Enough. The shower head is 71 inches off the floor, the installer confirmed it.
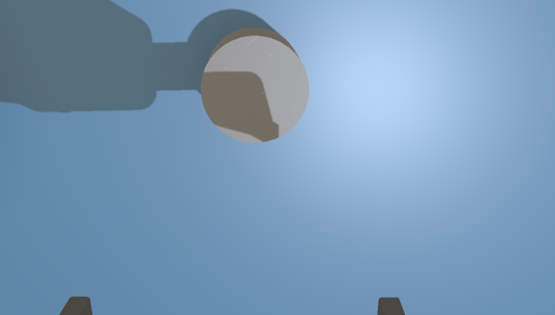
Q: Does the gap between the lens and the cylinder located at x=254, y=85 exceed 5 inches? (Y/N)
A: Y
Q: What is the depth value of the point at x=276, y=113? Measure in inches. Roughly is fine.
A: The camera sees the point at x=276, y=113 at a depth of 8 inches.
